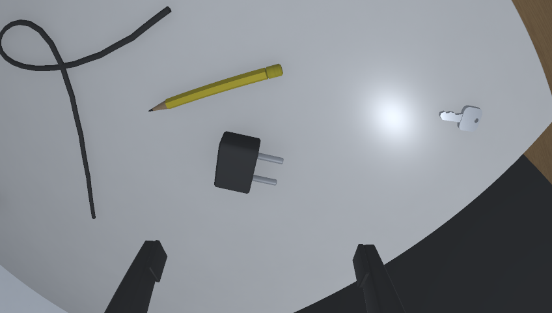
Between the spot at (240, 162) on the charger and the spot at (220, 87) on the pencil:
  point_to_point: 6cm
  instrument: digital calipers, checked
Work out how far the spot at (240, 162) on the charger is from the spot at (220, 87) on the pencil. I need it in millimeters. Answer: 60 millimetres
